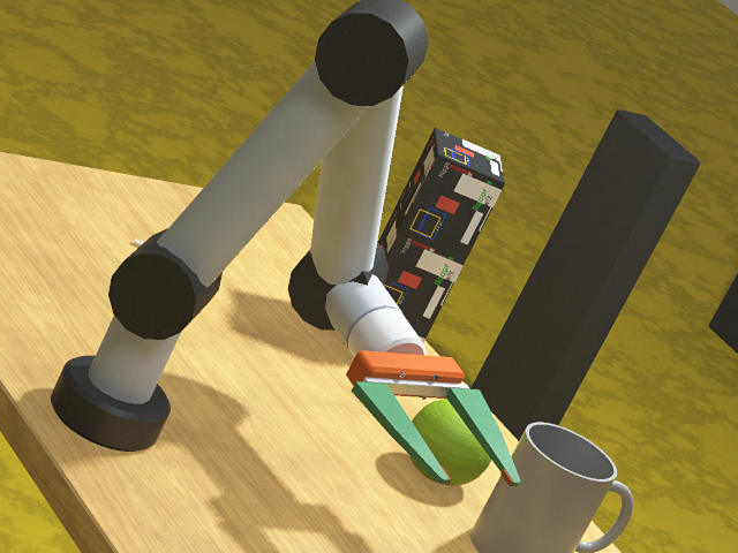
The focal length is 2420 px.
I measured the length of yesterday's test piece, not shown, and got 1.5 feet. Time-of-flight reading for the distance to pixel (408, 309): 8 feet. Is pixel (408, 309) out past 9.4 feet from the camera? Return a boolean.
False
